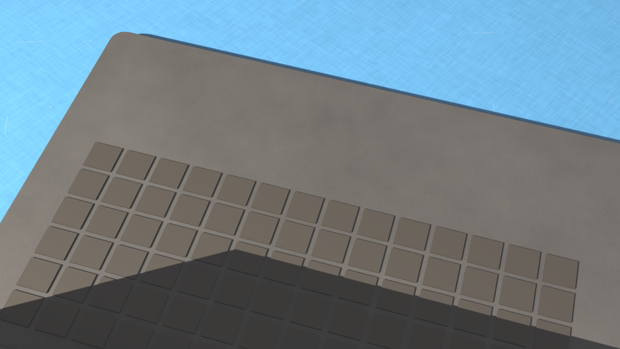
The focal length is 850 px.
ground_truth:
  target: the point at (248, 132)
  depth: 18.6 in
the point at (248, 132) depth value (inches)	18.6
